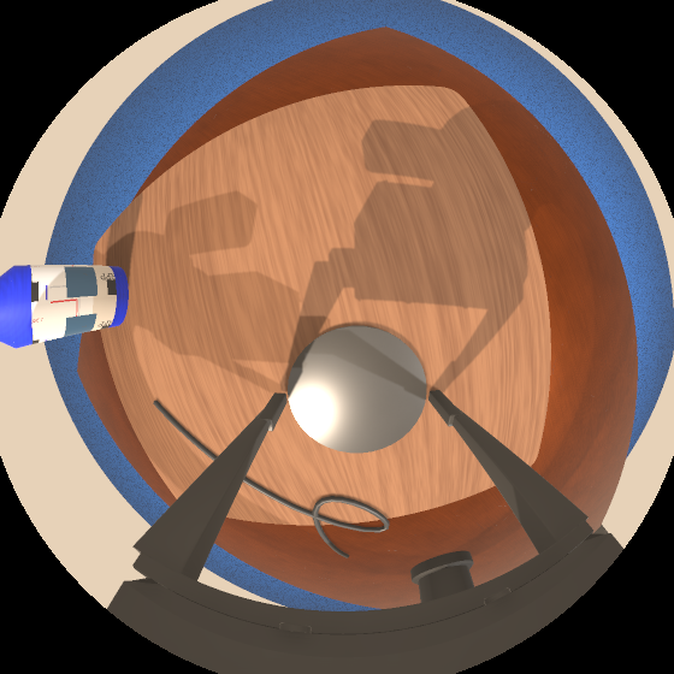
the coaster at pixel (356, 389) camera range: 13 centimeters
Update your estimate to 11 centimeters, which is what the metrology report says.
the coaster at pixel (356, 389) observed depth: 11 centimeters
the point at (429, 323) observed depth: 10 centimeters
